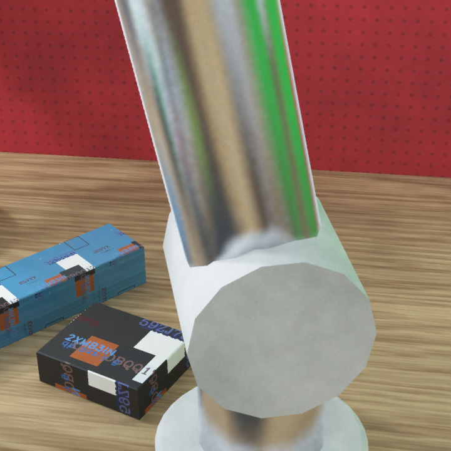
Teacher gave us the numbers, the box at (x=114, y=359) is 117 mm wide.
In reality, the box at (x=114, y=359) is 117 mm wide.
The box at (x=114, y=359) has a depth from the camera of 933 mm.
